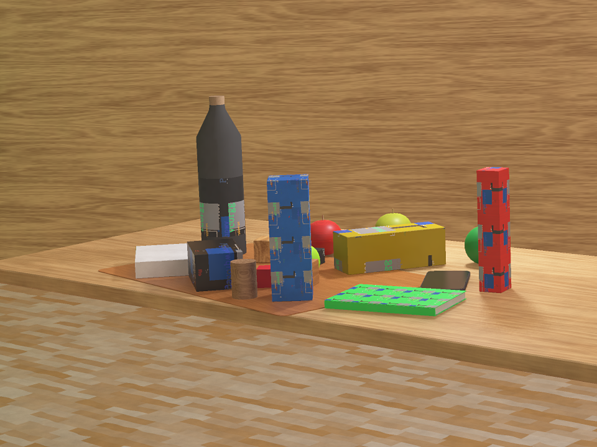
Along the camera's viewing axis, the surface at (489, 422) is 4.29 m out.
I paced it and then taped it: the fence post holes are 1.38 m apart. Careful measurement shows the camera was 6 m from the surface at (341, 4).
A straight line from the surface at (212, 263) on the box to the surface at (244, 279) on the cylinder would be 0.1 m long.
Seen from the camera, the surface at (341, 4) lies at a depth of 6 m.
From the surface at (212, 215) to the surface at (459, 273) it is 0.54 m.
